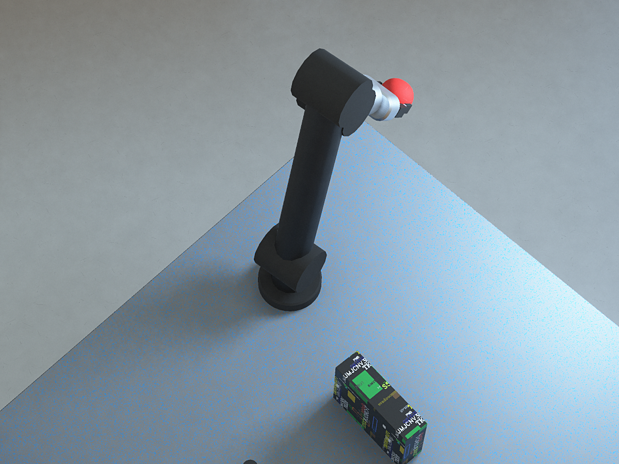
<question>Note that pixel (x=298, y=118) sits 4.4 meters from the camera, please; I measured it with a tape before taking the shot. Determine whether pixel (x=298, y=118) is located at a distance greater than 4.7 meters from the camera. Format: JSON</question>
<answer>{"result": false}</answer>
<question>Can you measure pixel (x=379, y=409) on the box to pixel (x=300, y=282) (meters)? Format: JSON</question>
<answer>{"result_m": 0.3}</answer>
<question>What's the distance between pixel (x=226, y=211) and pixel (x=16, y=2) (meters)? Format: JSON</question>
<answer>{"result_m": 0.9}</answer>
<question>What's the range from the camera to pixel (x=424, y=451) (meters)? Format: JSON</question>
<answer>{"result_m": 3.1}</answer>
